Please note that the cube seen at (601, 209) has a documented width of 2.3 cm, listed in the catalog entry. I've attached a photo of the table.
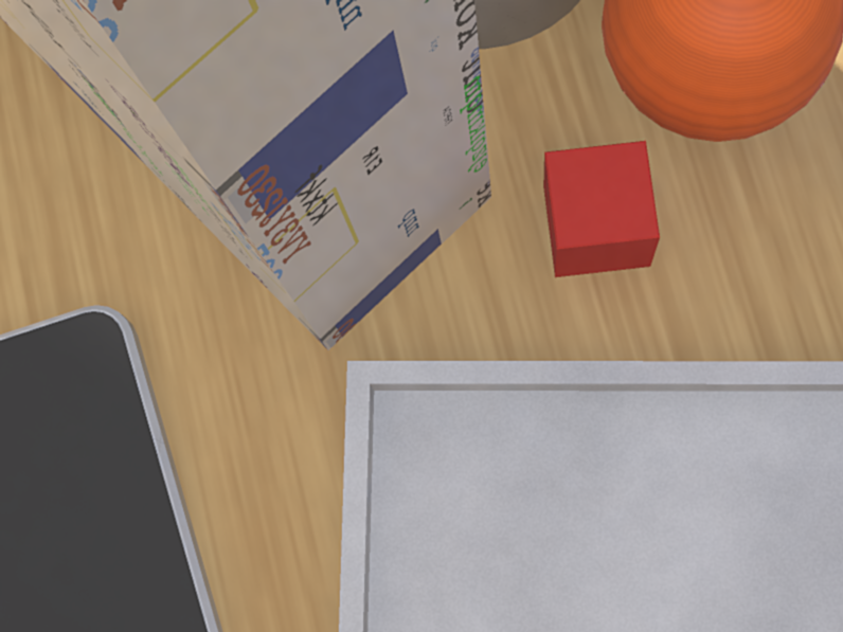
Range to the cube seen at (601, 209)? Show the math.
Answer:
Physical span: about 2.3 cm (from the question)
Opposite edges: (546, 215), (655, 202)
Span in pixels = sqrt((655 - 546)^2 + (215 - 202)^2) = 110 px
Focal length: about 1250 px
Distance = focal length * physical span / span in pixels = 1250 * 2.3 / 110 = 26.1 cm
